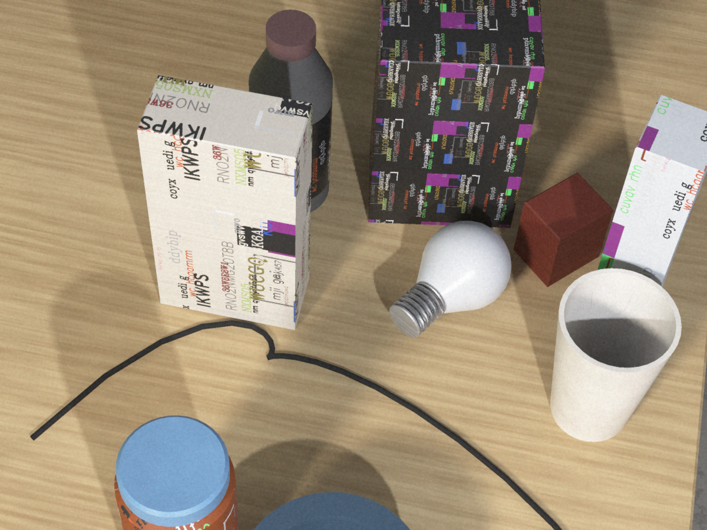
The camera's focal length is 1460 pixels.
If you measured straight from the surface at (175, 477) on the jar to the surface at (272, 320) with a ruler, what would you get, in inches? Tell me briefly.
8.4 inches
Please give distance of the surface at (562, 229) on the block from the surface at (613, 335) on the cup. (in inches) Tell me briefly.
Just about 3 inches.
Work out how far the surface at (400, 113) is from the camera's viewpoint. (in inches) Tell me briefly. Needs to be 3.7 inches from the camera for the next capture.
The depth is 34.7 inches.
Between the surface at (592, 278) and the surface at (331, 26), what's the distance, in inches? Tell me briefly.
It's about 13.3 inches.
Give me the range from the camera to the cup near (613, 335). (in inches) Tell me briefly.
Depth: 34.6 inches.
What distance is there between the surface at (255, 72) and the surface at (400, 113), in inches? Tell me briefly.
Approximately 3.6 inches.
